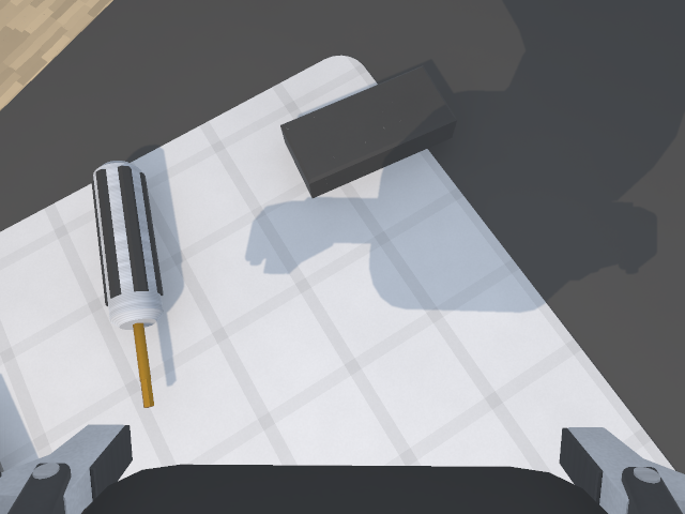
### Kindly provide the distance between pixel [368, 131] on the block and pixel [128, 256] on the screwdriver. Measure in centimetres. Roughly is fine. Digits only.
11

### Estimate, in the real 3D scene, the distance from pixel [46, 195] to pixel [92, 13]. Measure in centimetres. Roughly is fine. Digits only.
124

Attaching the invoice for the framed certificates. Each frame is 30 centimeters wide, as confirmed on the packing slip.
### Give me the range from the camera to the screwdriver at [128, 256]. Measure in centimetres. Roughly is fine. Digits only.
20

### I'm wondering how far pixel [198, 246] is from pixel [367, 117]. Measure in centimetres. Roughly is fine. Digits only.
9

